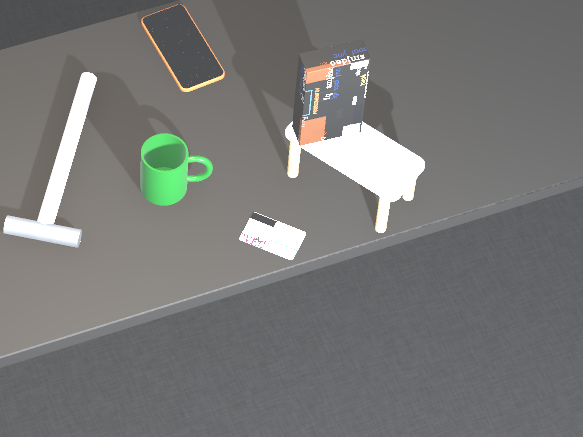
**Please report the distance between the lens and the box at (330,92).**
3.7 metres.

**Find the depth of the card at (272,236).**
3.9 metres.

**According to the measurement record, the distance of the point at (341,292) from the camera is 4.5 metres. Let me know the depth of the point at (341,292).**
4.5 metres.

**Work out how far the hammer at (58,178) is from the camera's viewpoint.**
3.8 metres.

